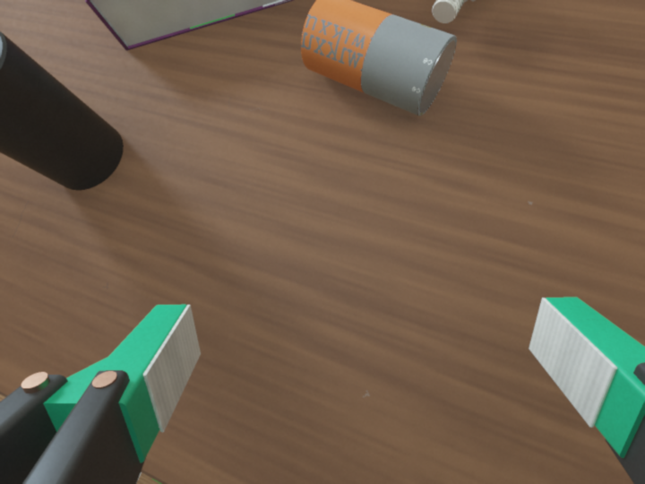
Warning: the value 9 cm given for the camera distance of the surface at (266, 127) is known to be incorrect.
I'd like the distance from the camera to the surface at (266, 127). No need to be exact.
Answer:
18 cm
